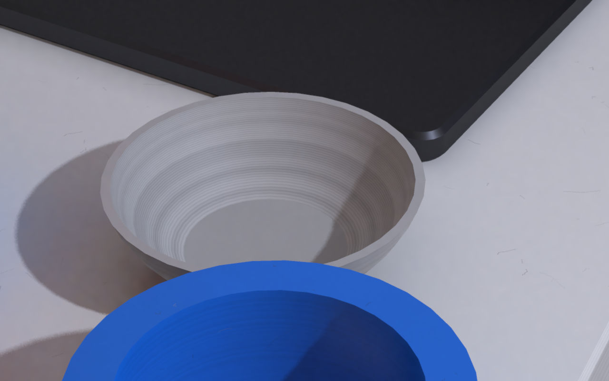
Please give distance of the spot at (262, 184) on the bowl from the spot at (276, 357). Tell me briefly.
~107 mm
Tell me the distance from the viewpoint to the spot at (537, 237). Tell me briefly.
Depth: 526 mm.
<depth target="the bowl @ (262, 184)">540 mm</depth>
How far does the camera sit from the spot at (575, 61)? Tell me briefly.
The camera is 613 mm from the spot at (575, 61).
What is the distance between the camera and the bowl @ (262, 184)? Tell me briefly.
Using the given value, 540 mm.
